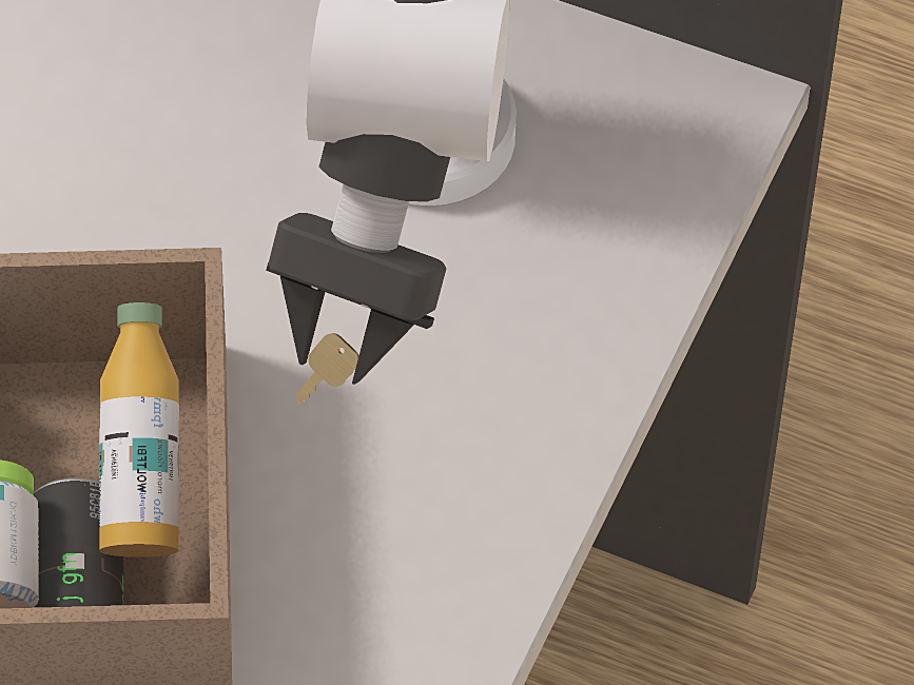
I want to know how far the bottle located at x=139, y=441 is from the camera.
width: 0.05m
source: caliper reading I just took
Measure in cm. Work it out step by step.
Real span: about 5.0 cm, as given
Edges: (100, 429), (178, 429)
Apparent span = 178 - 100 = 78 px
Focal length: about 4140 px
Distance from the camera = focal length * real span / apparent span = 4140 * 5.0 / 78 = 265.4 cm
